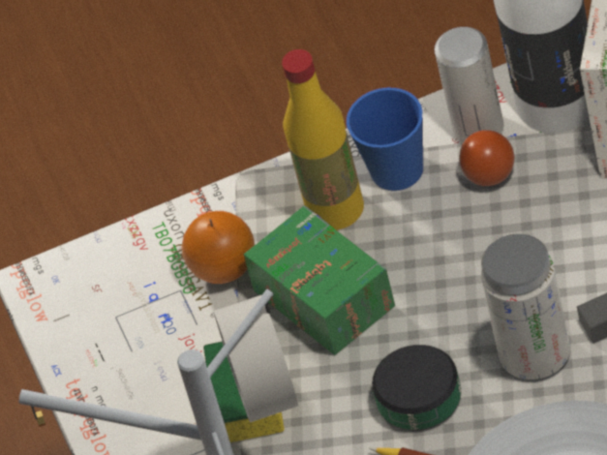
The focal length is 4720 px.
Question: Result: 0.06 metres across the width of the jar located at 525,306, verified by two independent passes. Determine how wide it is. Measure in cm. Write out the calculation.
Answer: True size ≈ 6.0 cm (given)
There's nothing to calculate: the width is 6.0 cm.
